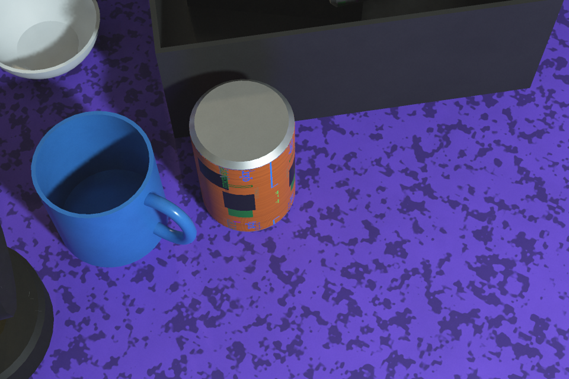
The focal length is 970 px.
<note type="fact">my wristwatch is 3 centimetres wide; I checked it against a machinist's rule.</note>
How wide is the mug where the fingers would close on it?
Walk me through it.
Distance from the camera ≈ 69.0 cm
Edge pixels: (52, 221), (156, 165)
Span in the image = √((156 − 52)² + (221 − 165)²) = 118 px
Actual span = distance from the camera × span in the image ÷ focal length = 69.0 × 118 ÷ 970 = 8.4 cm
